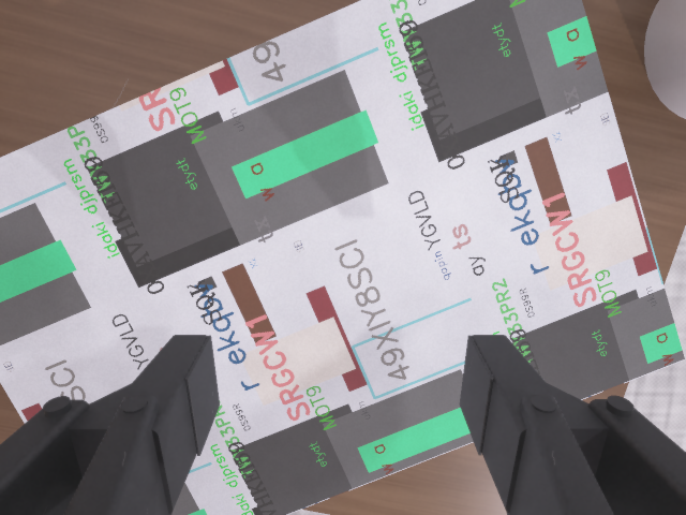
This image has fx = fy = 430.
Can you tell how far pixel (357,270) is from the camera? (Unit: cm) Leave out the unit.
15.2

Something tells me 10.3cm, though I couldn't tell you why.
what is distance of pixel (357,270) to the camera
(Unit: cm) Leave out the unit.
15.2

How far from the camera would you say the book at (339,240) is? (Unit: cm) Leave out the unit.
15

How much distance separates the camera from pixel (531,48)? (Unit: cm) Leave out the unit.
14.1

